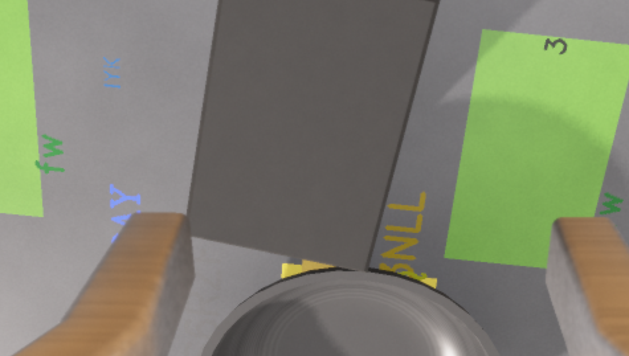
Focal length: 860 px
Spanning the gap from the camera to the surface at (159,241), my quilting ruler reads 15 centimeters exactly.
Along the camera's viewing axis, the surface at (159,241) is 15 centimeters out.
